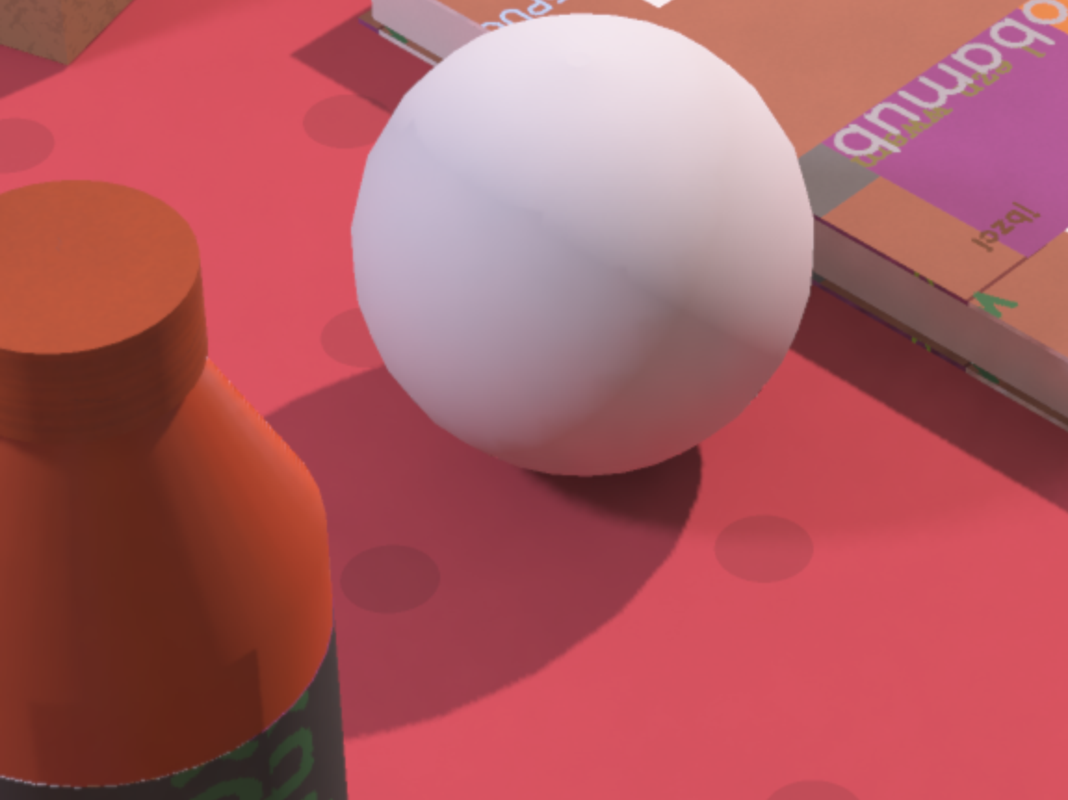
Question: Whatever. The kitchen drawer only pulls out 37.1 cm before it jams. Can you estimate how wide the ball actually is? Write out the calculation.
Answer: Depth ≈ 66.1 cm
Edge pixels: (420, 81), (745, 406)
Apparent size = sqrt((745 - 420)^2 + (406 - 81)^2) = 460 px
Focal length ≈ 4650 px
Actual size = depth * apparent size / focal length = 66.1 * 460 / 4650 = 6.5 cm
